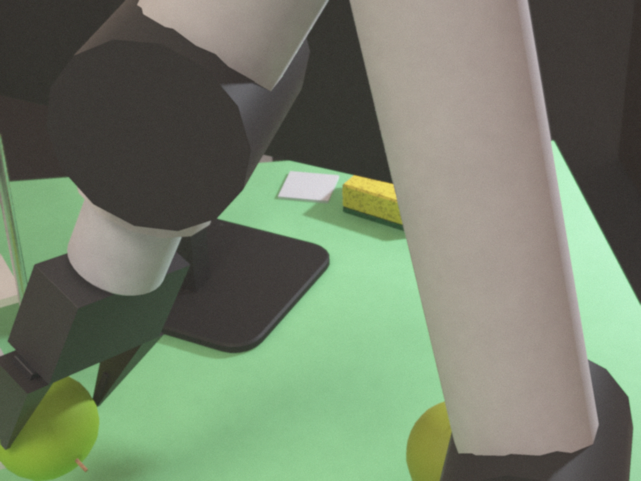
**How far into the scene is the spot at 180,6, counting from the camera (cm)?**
Approximately 63.1cm.

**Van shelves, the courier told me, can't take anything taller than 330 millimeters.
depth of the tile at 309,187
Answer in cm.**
Approximately 131.6cm.

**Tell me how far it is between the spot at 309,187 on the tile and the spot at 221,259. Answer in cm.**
Approximately 15.7cm.

